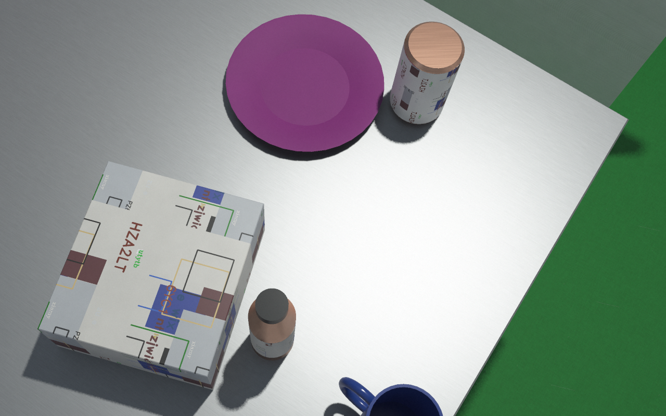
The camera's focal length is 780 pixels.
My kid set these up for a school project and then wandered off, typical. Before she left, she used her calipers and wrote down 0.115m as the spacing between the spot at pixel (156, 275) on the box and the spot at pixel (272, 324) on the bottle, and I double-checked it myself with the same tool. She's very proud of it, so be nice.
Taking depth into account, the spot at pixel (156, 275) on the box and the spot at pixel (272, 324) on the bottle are 0.115m apart.
